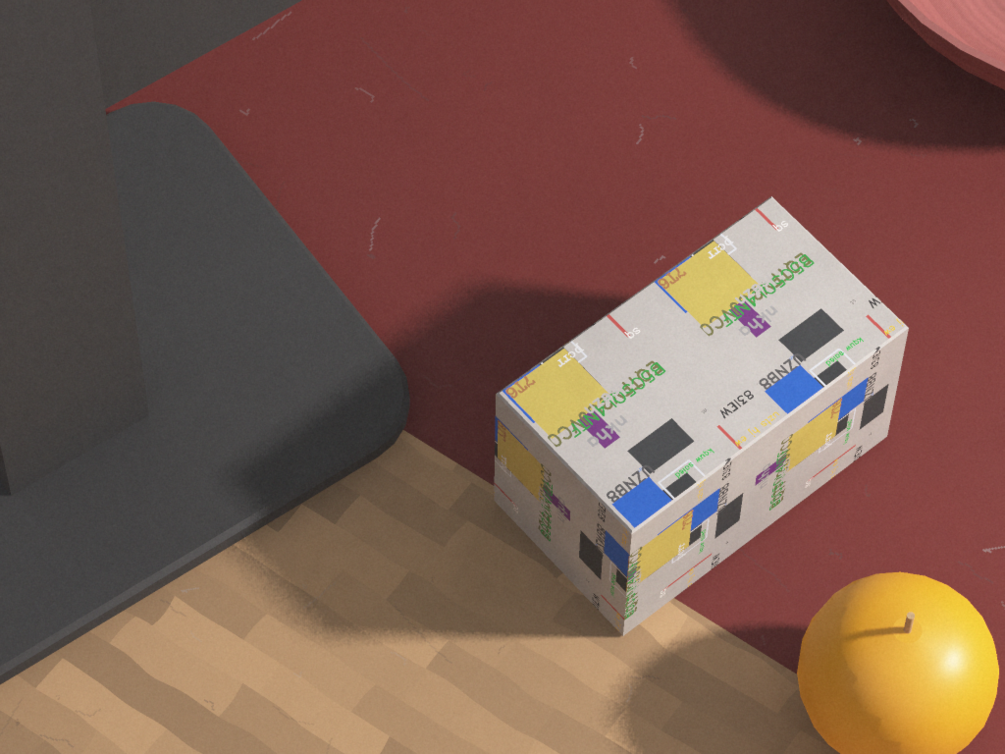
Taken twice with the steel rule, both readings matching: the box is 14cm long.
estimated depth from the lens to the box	118.5cm
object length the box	14cm
